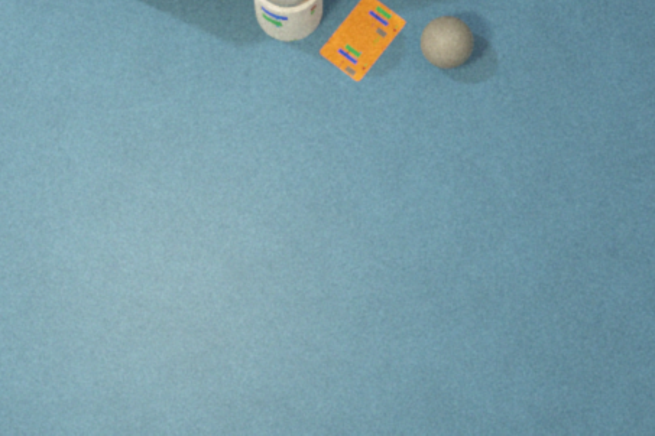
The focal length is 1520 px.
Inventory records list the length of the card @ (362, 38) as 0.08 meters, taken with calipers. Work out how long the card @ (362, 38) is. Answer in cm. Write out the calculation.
True size = 8.0 cm (given)
There's nothing to calculate: the length is 8.0 cm.
